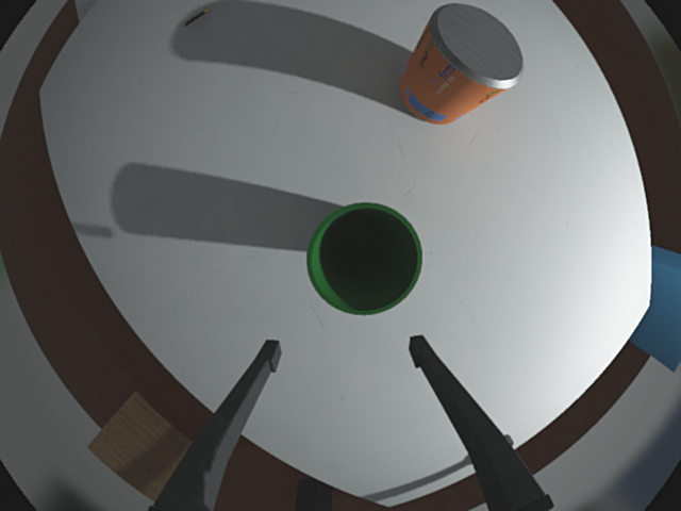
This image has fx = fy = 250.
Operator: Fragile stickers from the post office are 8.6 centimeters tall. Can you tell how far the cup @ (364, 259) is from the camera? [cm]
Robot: 22.6 centimeters.
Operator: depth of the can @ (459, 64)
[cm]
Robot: 10.5 centimeters.
